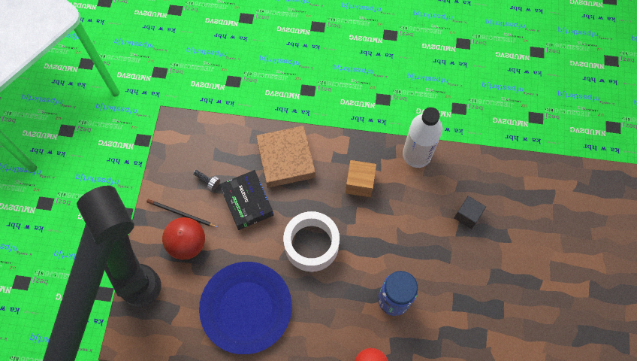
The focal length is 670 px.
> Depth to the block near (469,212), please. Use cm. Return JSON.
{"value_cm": 125.2}
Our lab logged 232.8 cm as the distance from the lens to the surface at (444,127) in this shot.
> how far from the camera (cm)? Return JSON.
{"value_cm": 232.8}
